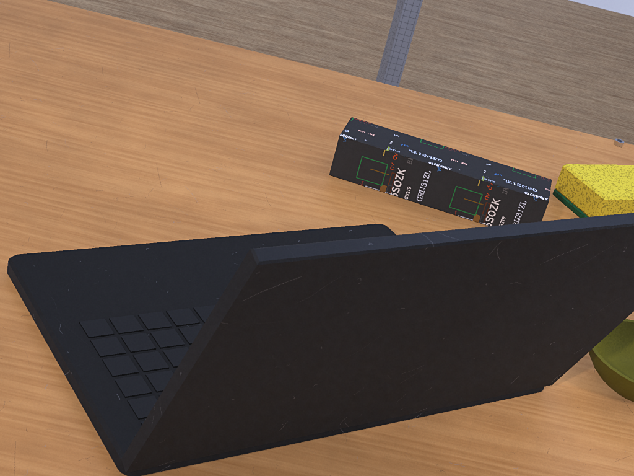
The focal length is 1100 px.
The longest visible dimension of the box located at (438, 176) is 18.2 cm.
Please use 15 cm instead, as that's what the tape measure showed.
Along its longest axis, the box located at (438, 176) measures 15 cm.
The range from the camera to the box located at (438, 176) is 75.9 cm.
